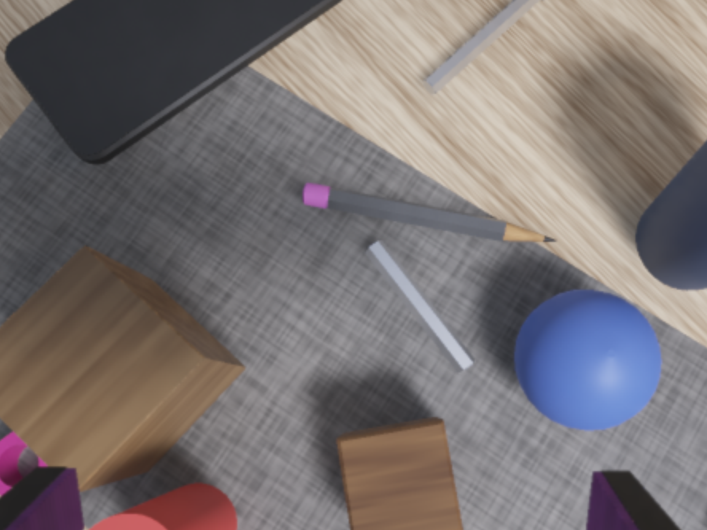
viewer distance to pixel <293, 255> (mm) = 272
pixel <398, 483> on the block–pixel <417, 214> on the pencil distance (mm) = 117
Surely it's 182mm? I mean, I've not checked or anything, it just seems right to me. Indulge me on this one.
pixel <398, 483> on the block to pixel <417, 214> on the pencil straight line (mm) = 117
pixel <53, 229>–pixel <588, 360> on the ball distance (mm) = 240
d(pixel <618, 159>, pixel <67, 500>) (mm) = 260
